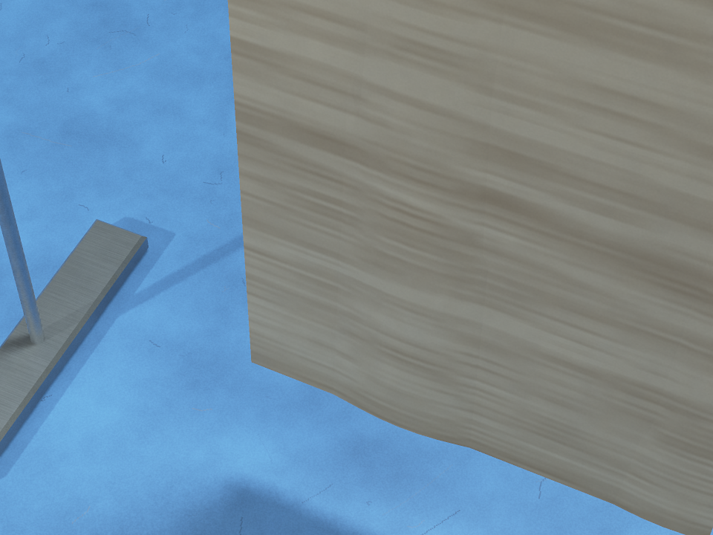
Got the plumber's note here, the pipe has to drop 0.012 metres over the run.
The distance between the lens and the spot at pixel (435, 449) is 0.691 metres.
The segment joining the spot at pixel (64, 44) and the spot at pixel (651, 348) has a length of 0.477 metres.
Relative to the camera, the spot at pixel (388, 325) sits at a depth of 0.563 metres.
